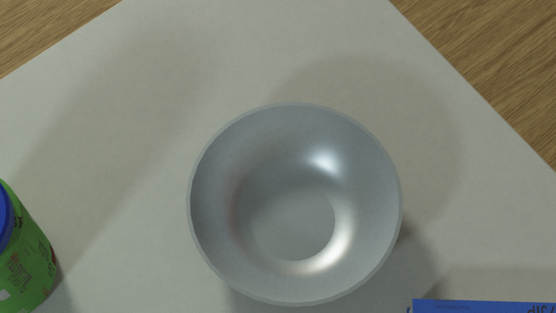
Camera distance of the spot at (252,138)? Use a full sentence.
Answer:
The range from the camera to the spot at (252,138) is 70.9 cm.
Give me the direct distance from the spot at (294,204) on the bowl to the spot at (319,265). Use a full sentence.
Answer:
The Euclidean distance from the spot at (294,204) on the bowl to the spot at (319,265) measures 5.2 cm.
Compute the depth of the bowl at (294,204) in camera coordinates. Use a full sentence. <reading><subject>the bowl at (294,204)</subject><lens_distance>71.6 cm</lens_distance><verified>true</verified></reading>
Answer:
Relative to the camera, the bowl at (294,204) sits at a depth of 71.6 cm.
